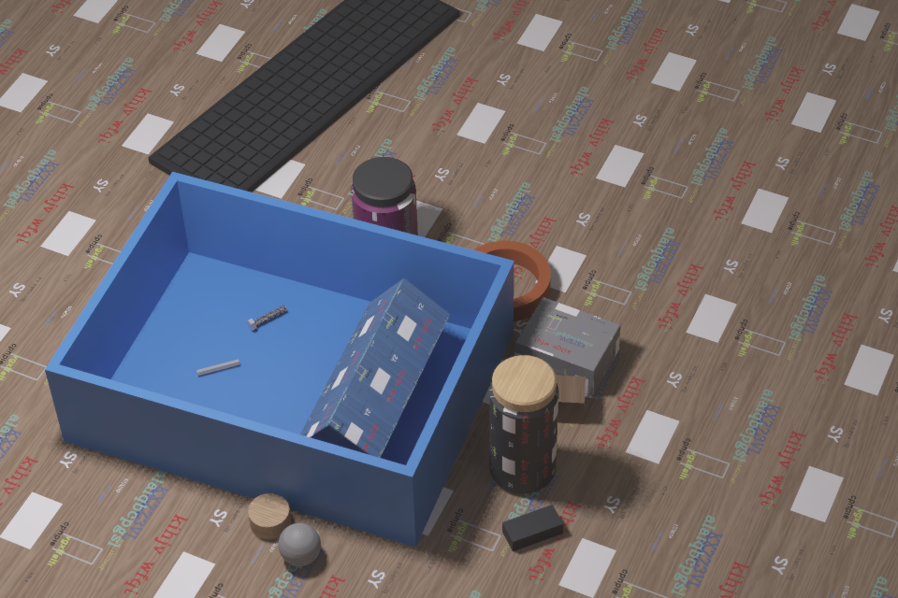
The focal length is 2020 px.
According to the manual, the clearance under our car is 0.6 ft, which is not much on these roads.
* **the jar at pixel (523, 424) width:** 0.2 ft
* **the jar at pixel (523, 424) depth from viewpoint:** 6.5 ft
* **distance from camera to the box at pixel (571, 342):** 7.1 ft
